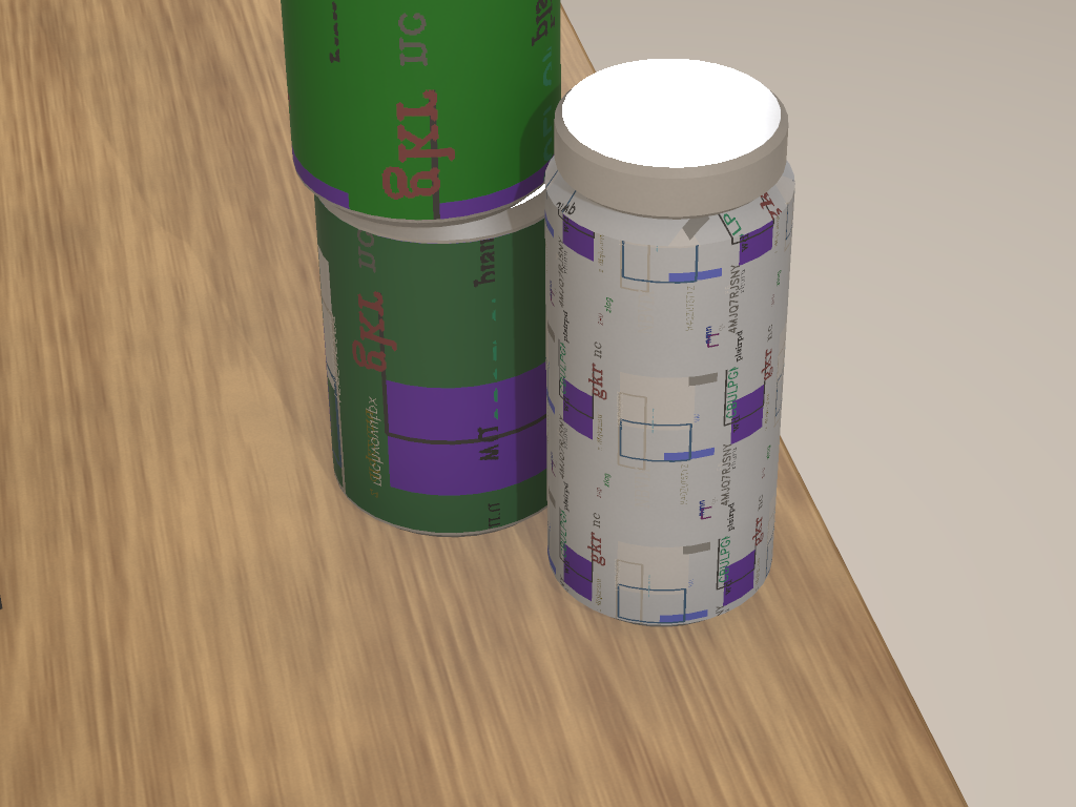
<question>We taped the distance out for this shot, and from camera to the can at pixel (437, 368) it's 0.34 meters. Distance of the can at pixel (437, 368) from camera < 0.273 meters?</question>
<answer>no</answer>
